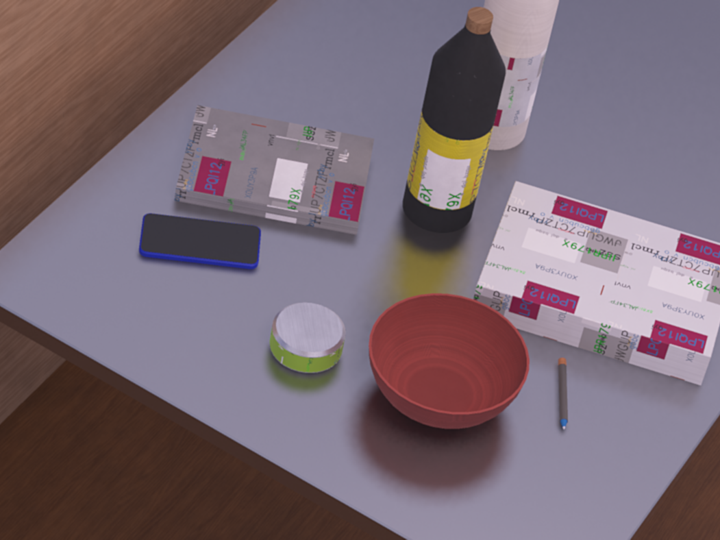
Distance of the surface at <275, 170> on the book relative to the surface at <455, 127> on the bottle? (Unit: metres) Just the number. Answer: 0.26
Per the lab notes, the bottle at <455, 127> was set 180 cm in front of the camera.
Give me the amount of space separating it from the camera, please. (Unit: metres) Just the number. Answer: 1.8
